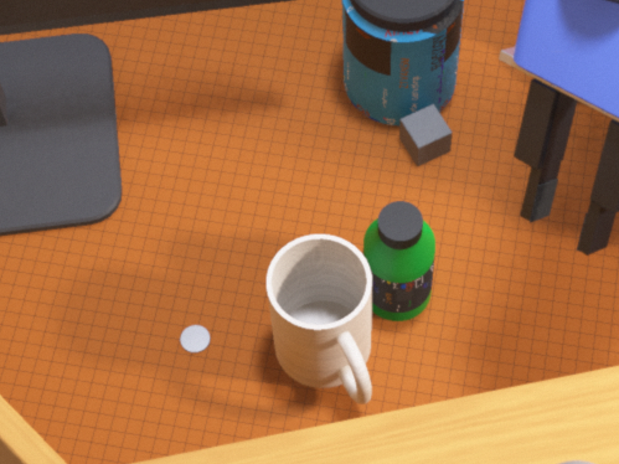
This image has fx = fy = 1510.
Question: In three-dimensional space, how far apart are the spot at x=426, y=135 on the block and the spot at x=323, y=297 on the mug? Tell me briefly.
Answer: Around 146 millimetres, point to point.

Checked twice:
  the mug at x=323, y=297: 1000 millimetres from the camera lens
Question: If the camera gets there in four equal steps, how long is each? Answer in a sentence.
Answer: Going by the figure you gave, it's 250 millimetres.

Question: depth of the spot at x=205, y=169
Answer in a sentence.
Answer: The depth is 1059 millimetres.

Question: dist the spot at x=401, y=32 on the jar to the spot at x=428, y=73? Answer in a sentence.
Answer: It comes to 51 millimetres.

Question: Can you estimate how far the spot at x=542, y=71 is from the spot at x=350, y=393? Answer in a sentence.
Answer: It comes to 297 millimetres.

